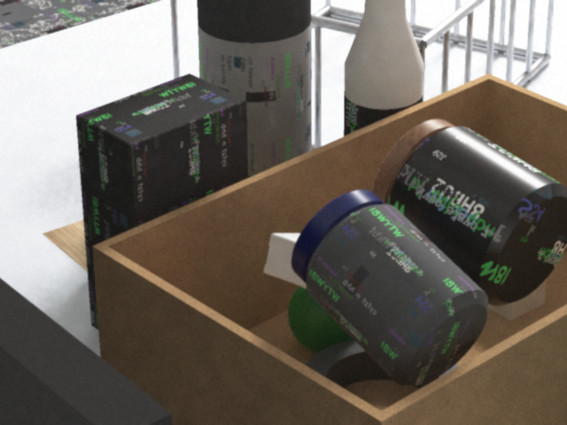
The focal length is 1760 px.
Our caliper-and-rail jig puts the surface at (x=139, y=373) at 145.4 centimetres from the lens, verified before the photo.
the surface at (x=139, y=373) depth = 145.4 centimetres
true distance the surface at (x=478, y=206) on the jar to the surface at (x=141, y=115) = 30.8 centimetres
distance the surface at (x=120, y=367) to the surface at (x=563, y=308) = 37.7 centimetres
